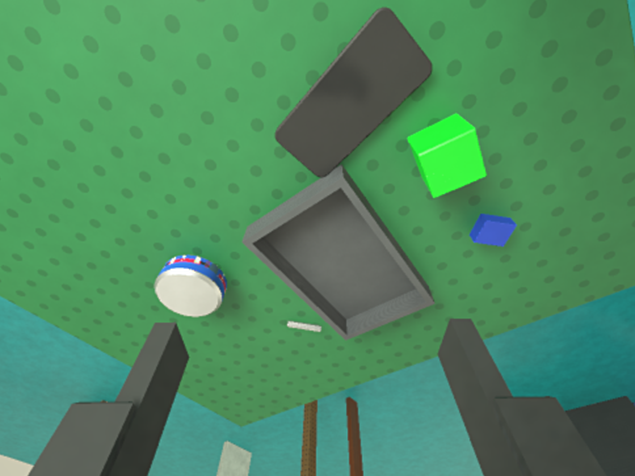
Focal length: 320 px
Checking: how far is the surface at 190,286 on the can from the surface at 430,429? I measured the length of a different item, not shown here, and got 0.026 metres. 2.689 metres
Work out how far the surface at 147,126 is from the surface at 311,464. 2.055 metres
